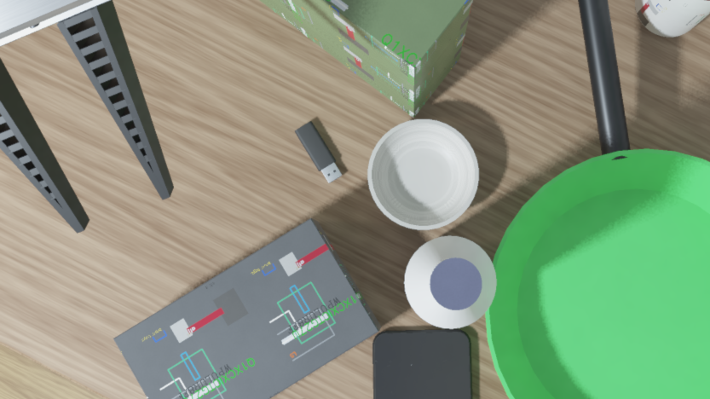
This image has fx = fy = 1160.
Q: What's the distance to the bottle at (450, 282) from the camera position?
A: Close to 66.2 cm.
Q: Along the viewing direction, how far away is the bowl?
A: Depth: 89.7 cm.
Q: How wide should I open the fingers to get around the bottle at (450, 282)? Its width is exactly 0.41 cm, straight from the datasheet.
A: About 5.8 cm, going by the photo. Is 0.41 cm a typo?
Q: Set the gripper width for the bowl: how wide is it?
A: About 8.4 cm.
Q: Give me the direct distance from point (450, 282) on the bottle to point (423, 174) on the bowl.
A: The distance is about 24.1 cm.
